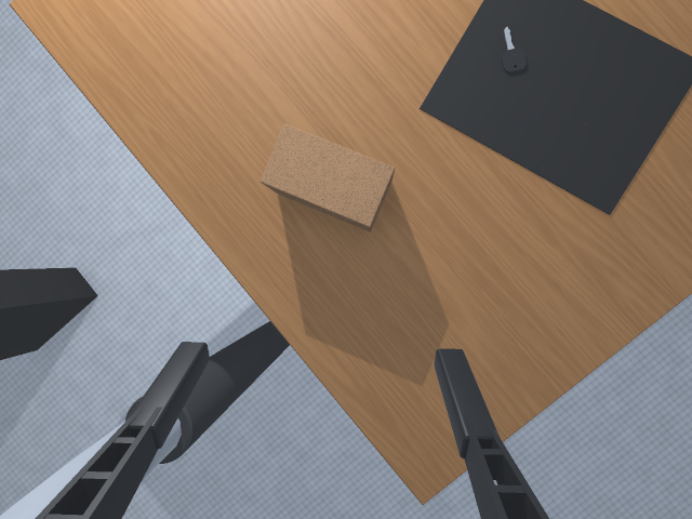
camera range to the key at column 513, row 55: 435 millimeters.
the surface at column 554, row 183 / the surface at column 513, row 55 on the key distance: 162 millimeters.
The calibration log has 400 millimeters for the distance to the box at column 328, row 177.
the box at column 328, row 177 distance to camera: 400 millimeters.
